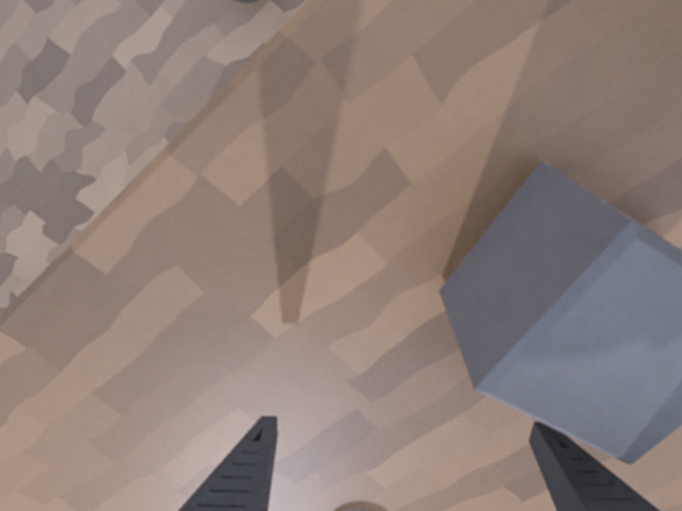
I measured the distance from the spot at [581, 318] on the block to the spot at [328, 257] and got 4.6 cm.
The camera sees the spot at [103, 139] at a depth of 85.9 cm.
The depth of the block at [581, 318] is 6.1 cm.
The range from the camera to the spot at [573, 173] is 8.3 cm.
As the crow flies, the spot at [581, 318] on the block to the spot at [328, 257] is 4.6 cm.
